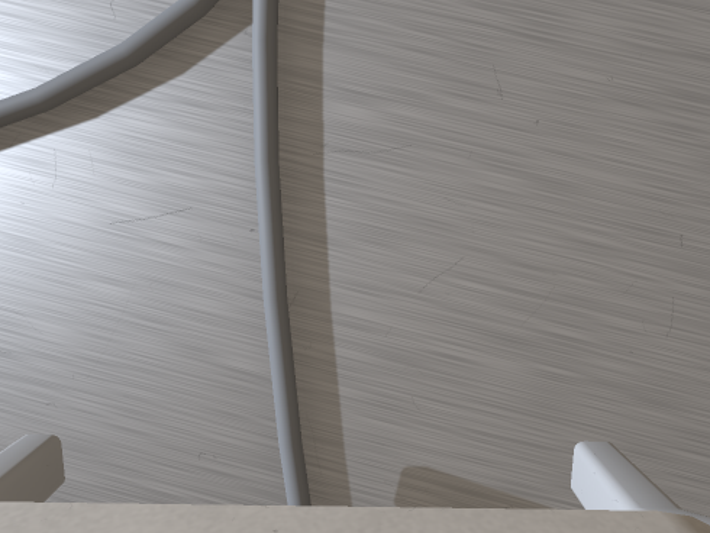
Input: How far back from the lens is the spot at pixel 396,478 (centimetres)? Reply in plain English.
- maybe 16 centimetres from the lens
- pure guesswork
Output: The camera is 14 centimetres from the spot at pixel 396,478.
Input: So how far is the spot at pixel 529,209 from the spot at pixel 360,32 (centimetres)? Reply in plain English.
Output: It comes to 6 centimetres.
